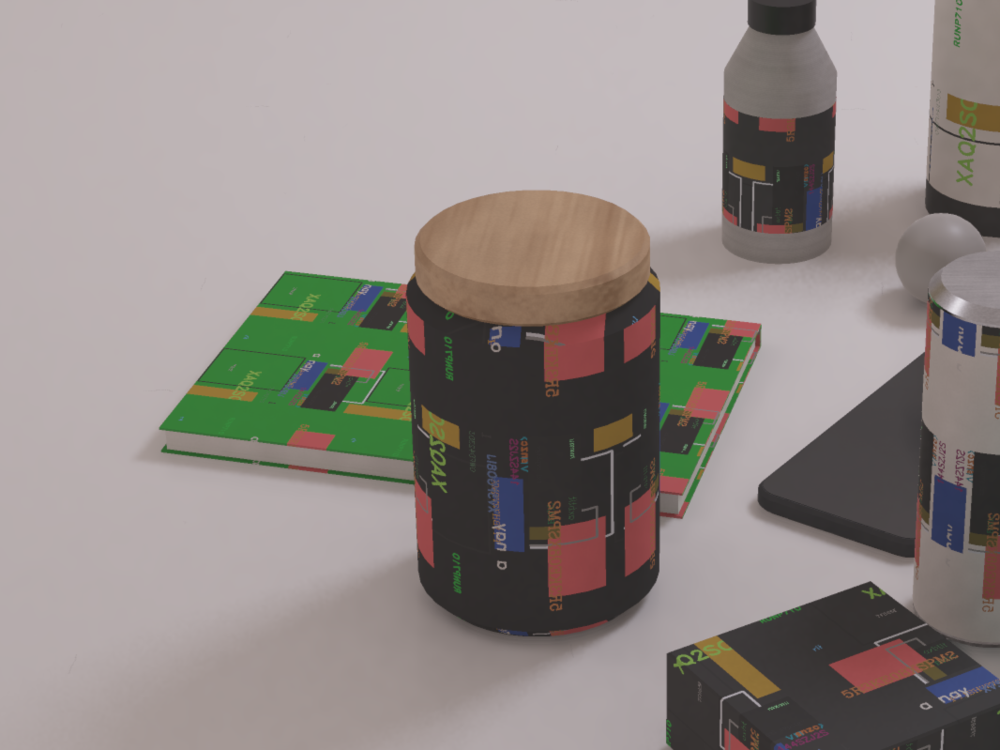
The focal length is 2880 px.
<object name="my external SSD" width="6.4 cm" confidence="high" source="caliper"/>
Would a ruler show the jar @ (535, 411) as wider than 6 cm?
yes

